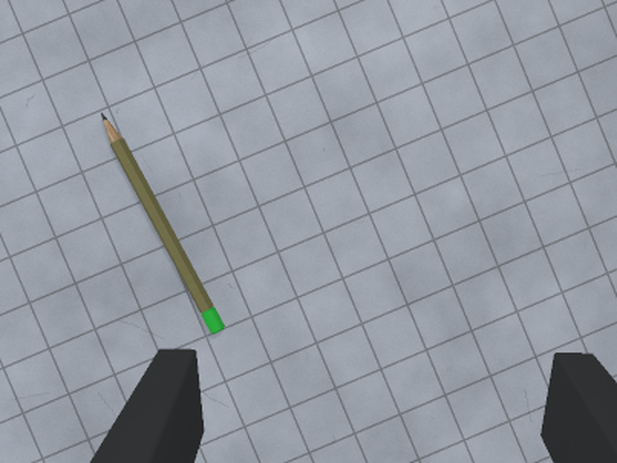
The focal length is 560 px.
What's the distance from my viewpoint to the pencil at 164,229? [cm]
30.7
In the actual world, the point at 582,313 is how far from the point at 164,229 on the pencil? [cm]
23.8
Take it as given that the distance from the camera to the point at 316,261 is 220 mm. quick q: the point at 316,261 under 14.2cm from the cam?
no
